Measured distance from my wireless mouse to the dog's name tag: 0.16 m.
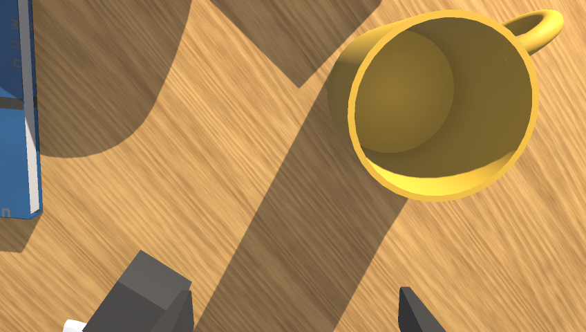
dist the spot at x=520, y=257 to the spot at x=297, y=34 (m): 0.224
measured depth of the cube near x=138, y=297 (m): 0.264
